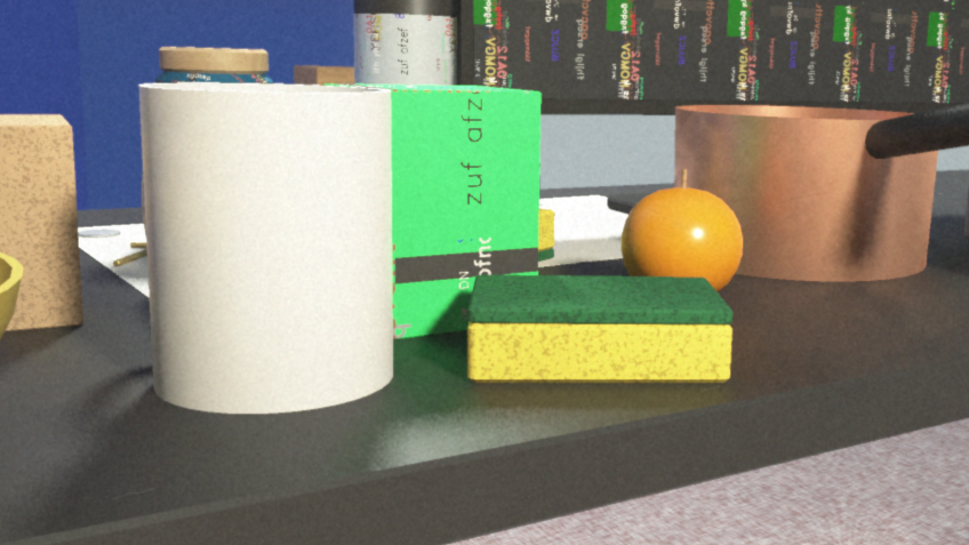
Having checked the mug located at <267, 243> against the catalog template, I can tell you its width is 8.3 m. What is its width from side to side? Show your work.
8.3 m can't be right, so I'll go by the picture.
Depth ≈ 39.2 cm
Edges: (147, 249), (391, 247)
Apparent span = sqrt((391 - 147)^2 + (249 - 247)^2) = 244 px
Focal length ≈ 1090 px
Physical span = depth * apparent span / focal length = 39.2 * 244 / 1090 = 8.8 cm
